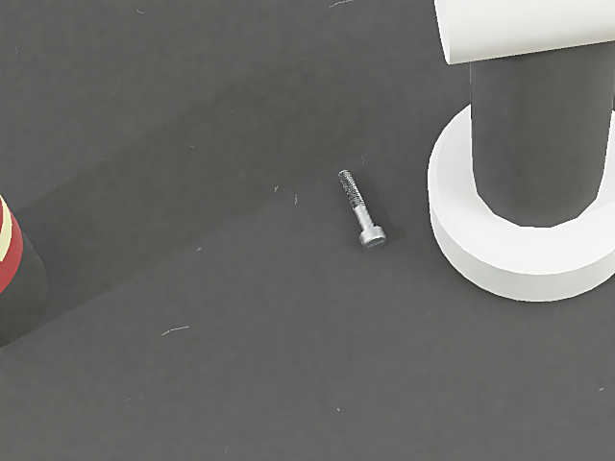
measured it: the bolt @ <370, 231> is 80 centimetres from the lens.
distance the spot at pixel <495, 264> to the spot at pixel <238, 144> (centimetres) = 19
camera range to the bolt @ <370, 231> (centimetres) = 80
